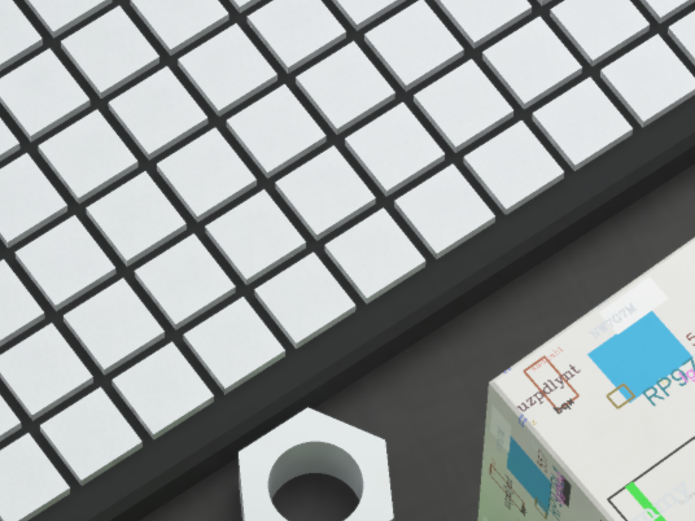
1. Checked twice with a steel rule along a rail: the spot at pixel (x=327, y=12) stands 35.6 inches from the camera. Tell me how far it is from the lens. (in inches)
35.6
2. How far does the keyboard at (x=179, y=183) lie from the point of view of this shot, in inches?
35
